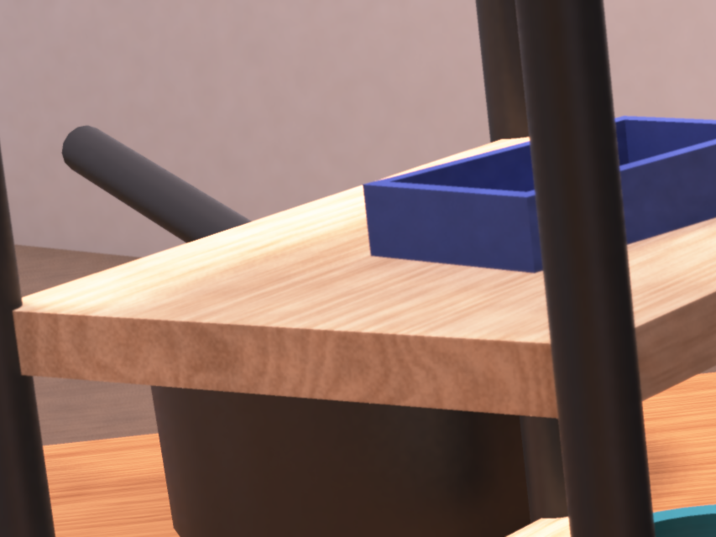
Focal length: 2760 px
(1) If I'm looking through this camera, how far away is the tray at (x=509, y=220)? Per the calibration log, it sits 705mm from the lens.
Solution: 705mm
